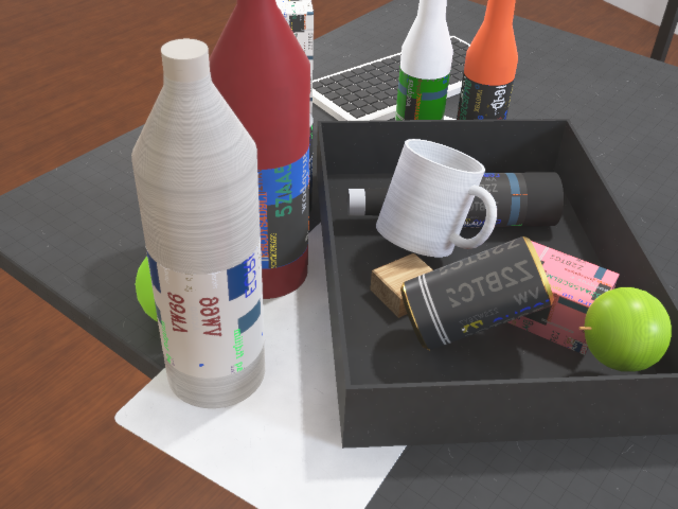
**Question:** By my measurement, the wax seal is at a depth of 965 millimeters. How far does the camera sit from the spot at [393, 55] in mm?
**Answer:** approximately 1173 millimeters

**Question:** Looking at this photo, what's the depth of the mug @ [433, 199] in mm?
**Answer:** approximately 741 millimeters

